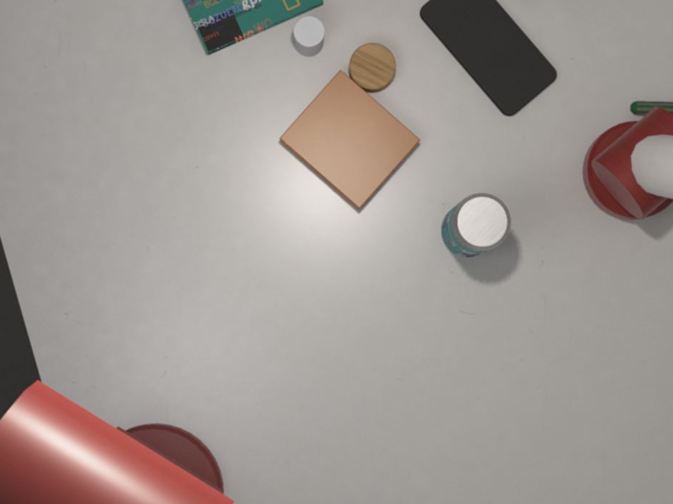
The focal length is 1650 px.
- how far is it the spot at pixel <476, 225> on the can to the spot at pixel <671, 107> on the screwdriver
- 10.6 inches
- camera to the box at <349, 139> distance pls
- 63.1 inches
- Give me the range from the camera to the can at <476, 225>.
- 58.8 inches
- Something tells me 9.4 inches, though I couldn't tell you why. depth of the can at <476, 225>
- 58.8 inches
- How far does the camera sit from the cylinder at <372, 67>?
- 63.3 inches
